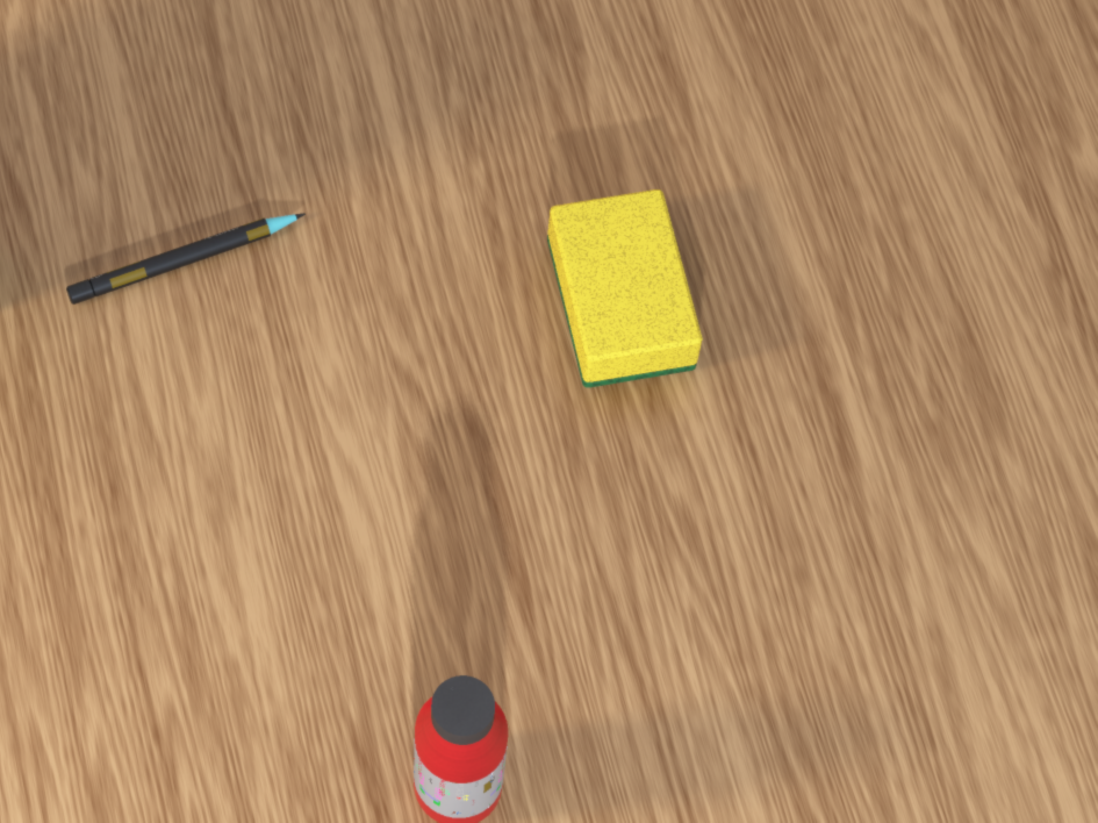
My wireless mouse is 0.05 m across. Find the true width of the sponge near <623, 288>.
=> 0.07 m
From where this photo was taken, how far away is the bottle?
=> 1.24 m
